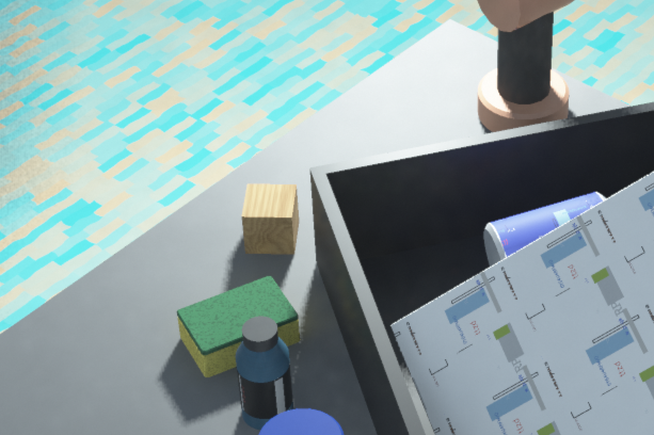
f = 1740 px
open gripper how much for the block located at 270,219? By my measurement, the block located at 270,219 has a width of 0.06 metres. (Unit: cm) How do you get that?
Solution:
Actual size = 6.0 cm, as given
Answer: 6.0 cm
